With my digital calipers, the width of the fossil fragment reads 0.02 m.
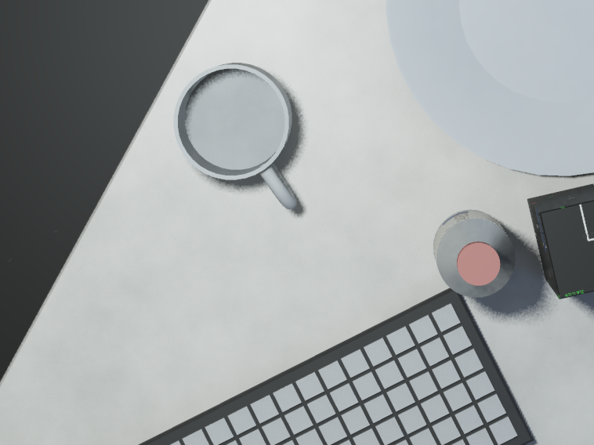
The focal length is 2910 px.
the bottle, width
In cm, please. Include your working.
Distance ≈ 206.9 cm
Edge pixels: (439, 270), (508, 236)
Apparent size = √((508 - 439)² + (270 - 236)²) = 77 px
Actual size = distance · apparent size / focal length = 206.9 · 77 / 2910 = 5.5 cm
